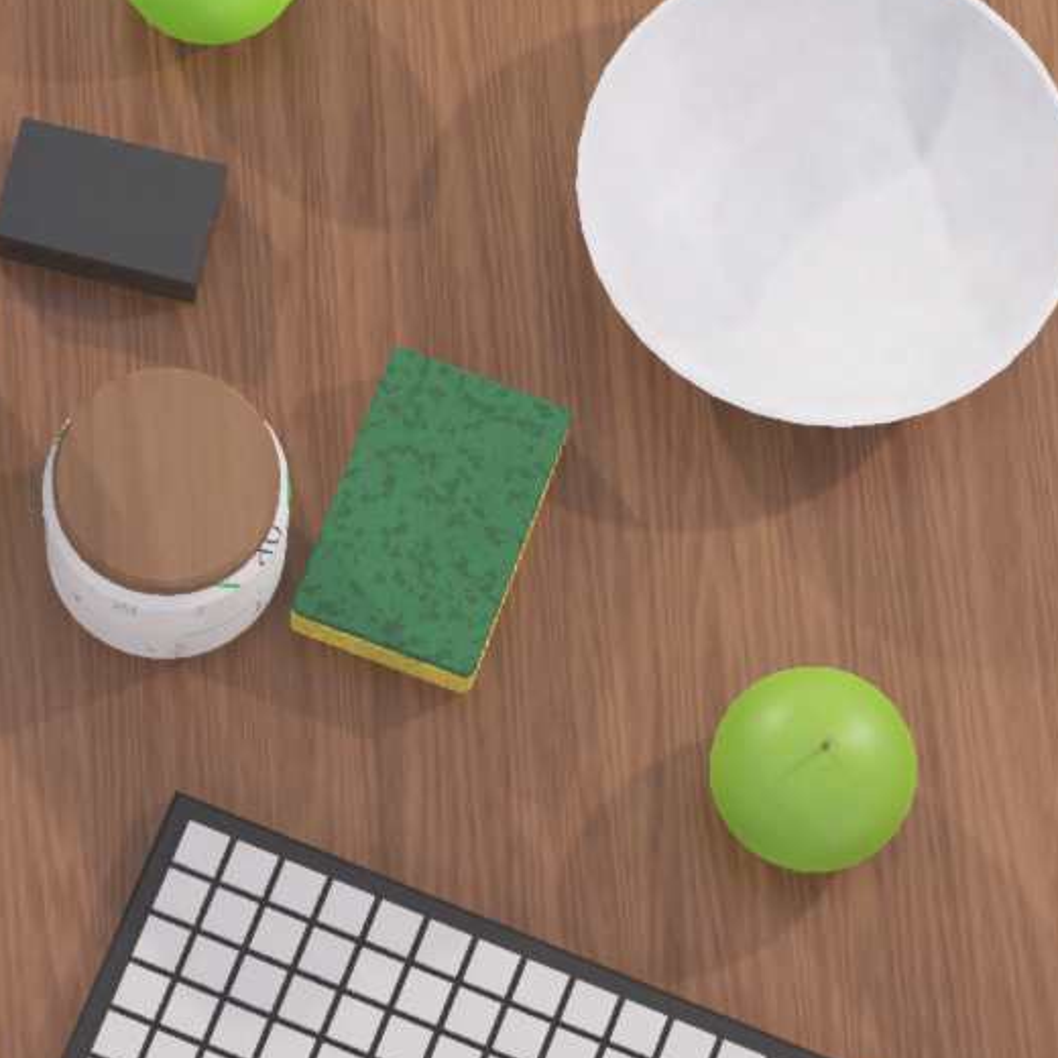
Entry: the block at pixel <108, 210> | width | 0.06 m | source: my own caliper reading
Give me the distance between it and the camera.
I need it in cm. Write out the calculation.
Physical size = 6.0 cm, as given
Endpoints: (91, 277), (124, 141)
Size in the image = √((124 - 91)² + (277 - 141)²) = 140 px
Focal length ≈ 5150 px
Distance = focal length × physical size / size in the image = 5150 × 6.0 / 140 = 220.7 cm
